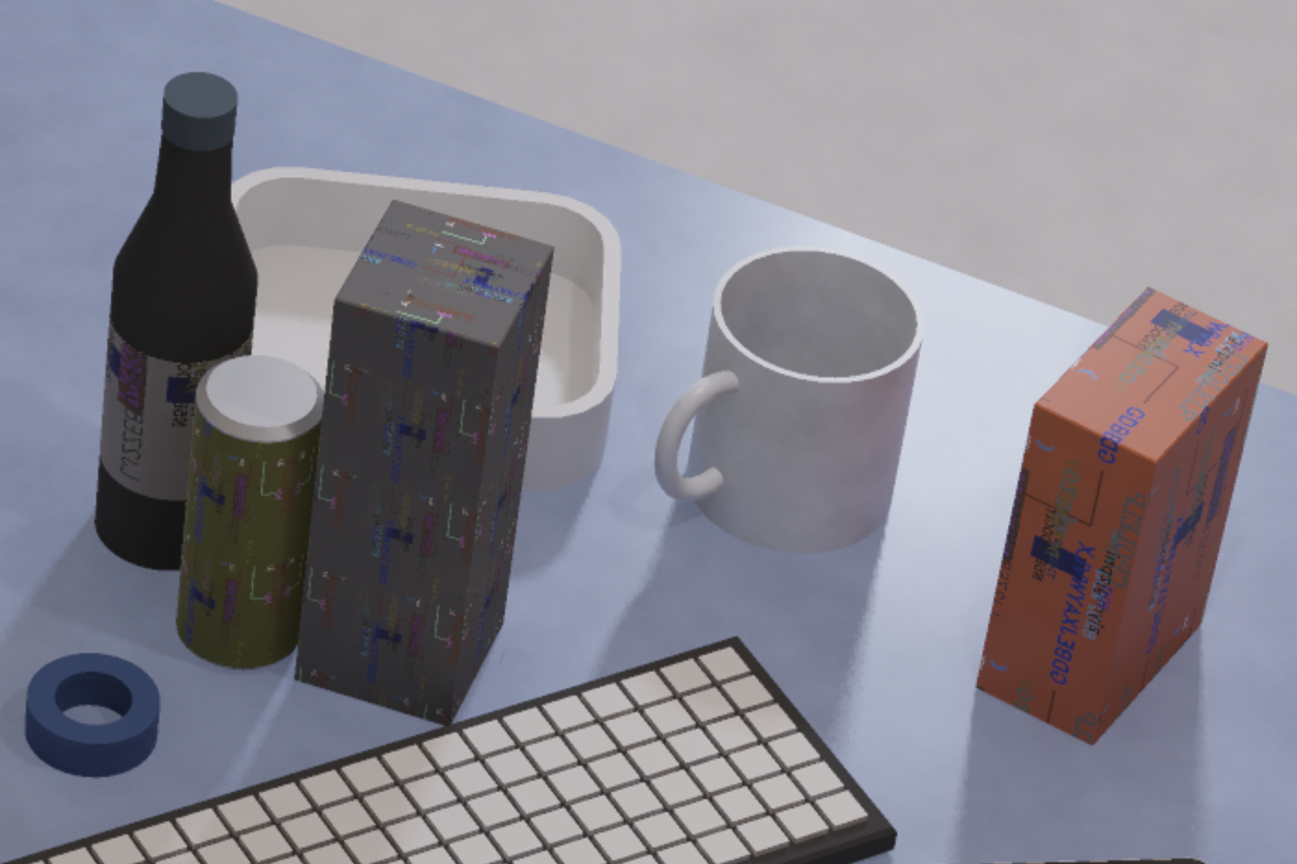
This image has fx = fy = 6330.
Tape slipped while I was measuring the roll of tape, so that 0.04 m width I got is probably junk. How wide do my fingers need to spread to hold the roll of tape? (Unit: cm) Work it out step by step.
Distance ~ 259.1 cm
Opposite edges: (26, 715), (158, 715)
Size in pixels = 158 - 26 = 132 px
Actual size = distance * size in pixels / focal length = 259.1 * 132 / 6330 = 5.4 cm
